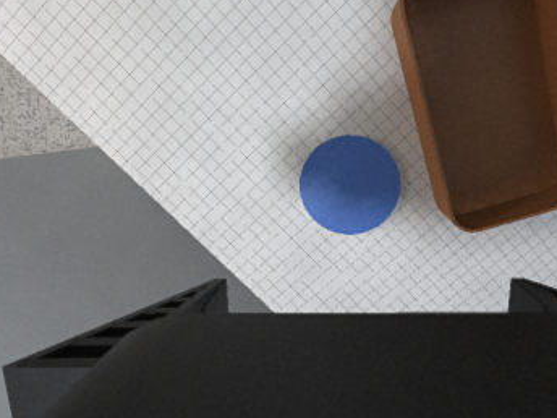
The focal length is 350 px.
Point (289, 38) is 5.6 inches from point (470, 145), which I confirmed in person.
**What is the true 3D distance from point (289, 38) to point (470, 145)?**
5.6 inches.

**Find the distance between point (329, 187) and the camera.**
9.8 inches.

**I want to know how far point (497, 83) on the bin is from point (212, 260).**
25.8 inches.

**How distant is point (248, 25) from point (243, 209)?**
4.9 inches.

